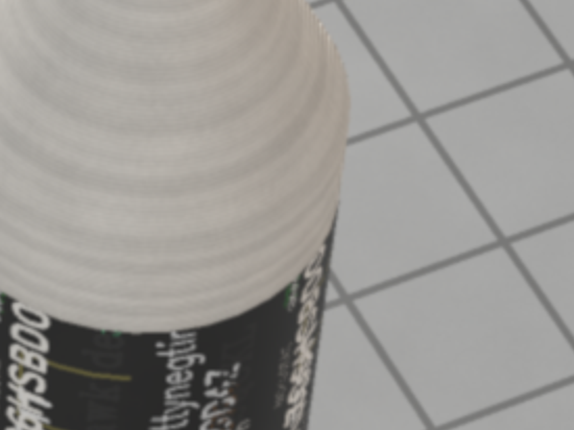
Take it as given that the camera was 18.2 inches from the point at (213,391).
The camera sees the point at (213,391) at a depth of 18.2 inches.
